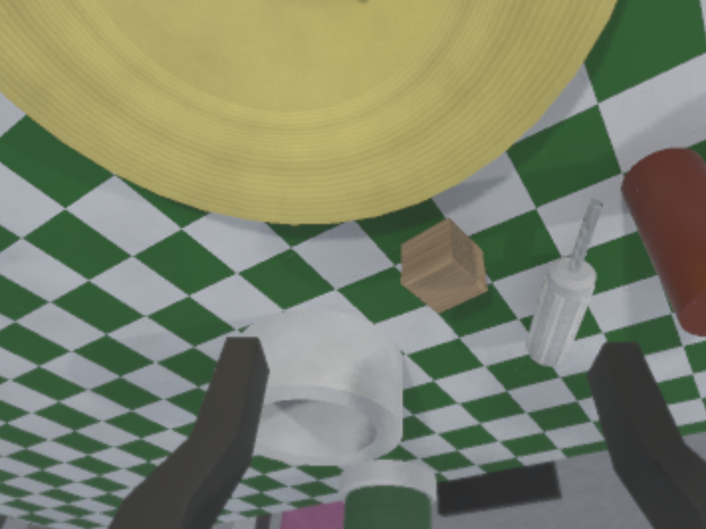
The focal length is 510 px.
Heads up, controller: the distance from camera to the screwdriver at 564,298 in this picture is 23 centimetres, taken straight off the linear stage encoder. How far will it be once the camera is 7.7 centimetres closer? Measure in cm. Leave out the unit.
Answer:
15.3
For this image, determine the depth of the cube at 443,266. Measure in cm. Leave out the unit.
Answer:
21.1
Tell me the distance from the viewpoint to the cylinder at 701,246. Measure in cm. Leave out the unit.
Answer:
15.9
